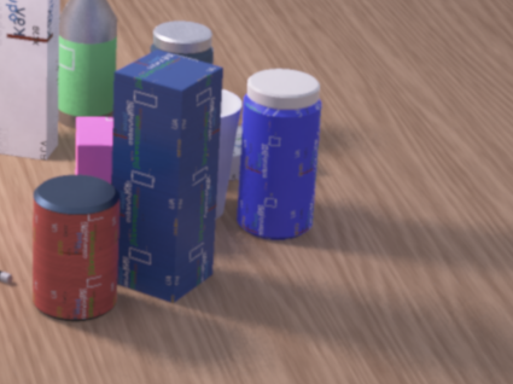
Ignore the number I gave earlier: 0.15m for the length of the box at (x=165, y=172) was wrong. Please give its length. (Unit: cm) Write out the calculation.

Distance ≈ 169.0 cm
Edges: (157, 298), (169, 53)
Span in pixels = sqrt((169 - 157)^2 + (298 - 53)^2) = 245 px
Focal length ≈ 1920 px
Real span = distance * span in pixels / focal length = 169.0 * 245 / 1920 = 21.6 cm
